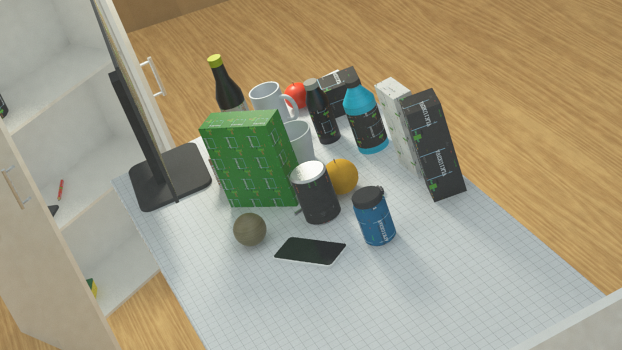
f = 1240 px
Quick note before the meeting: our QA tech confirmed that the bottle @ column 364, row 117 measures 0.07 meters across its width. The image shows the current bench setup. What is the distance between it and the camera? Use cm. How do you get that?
Real size = 7.0 cm (given)
Edge pixels: (347, 119), (378, 109)
Size in the image = √((378 - 347)² + (119 - 109)²) = 33 px
Distance = focal length · real size / size in the image = 1240 · 7.0 / 33 = 263.0 cm
